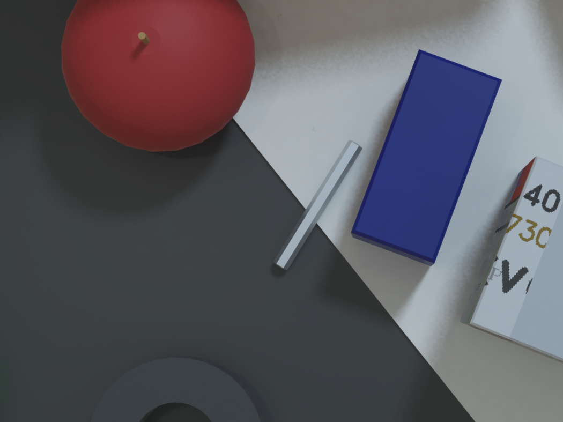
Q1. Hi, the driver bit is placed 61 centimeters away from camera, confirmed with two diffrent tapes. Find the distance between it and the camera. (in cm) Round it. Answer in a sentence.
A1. It's 61 centimeters away.

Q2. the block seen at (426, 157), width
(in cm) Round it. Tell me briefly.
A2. 3 centimeters wide.

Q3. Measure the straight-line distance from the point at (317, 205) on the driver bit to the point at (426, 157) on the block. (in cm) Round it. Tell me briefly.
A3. 6 centimeters

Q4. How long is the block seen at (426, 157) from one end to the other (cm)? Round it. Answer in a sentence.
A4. It's 7 centimeters long.

